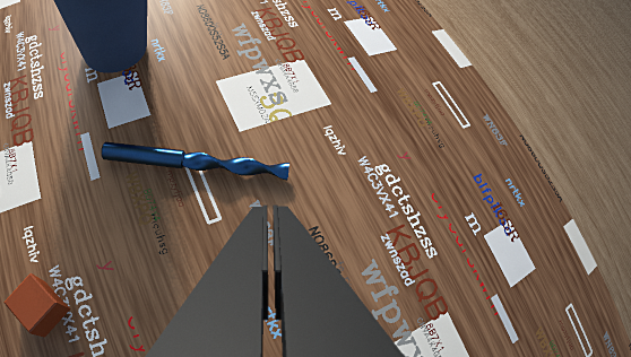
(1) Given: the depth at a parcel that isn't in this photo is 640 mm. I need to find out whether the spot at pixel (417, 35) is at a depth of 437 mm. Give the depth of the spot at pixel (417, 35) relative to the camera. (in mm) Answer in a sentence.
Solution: It's 387 mm away.
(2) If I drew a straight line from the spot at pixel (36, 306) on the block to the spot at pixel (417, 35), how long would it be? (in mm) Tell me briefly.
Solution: Close to 390 mm.
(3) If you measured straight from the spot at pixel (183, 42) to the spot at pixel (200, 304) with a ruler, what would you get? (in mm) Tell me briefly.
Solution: Roughly 286 mm.
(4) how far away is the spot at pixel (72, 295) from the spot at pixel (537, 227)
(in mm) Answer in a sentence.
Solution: The distance is about 352 mm.
